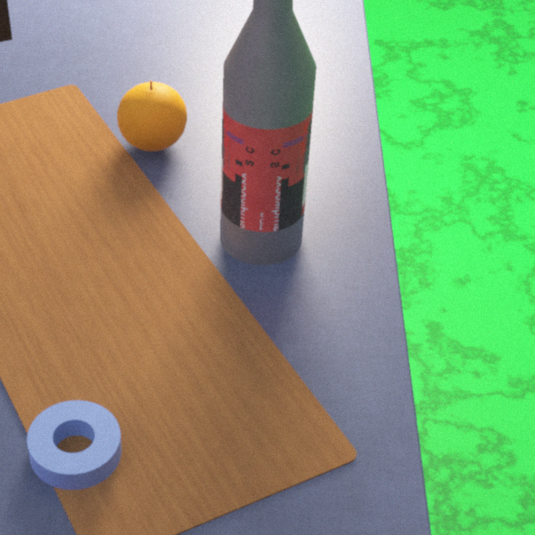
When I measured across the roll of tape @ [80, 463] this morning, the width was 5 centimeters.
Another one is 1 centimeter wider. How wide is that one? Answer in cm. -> 6 centimeters.
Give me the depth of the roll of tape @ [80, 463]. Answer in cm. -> 59.1 centimeters.
